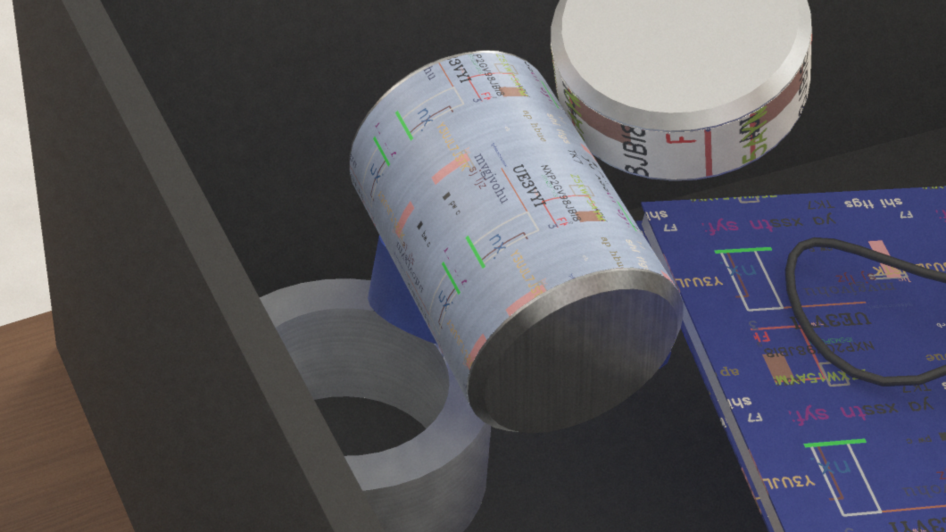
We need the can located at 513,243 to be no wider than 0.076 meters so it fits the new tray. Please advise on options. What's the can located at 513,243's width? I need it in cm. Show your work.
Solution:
Distance ≈ 65.0 cm
Edges: (411, 293), (612, 187)
Size in the image = √((612 − 411)² + (293 − 187)²) = 227 px
Focal length ≈ 2050 px
Actual size = distance × size in the image ÷ focal length = 65.0 × 227 ÷ 2050 = 7.2 cm
